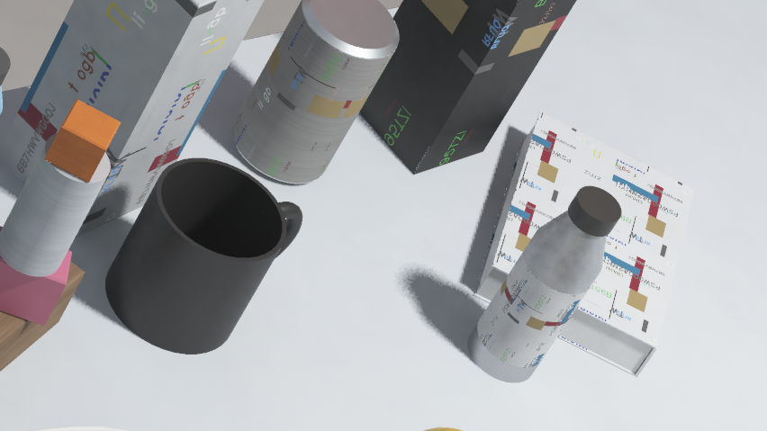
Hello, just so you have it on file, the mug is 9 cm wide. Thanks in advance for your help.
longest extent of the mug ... 13 cm
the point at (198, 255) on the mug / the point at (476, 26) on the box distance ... 32 cm
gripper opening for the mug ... 9 cm
